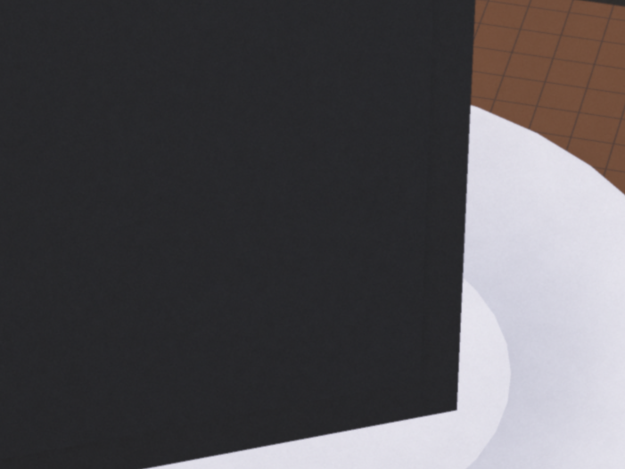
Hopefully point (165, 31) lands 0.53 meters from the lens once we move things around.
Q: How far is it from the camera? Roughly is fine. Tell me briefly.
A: Maybe 0.62 meters.
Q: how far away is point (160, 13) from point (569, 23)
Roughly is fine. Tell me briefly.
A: Looks like 0.47 meters.
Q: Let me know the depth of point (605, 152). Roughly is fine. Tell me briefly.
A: Maybe 1.02 meters.
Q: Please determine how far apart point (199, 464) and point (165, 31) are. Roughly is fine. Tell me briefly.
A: Estimated: 0.3 meters.
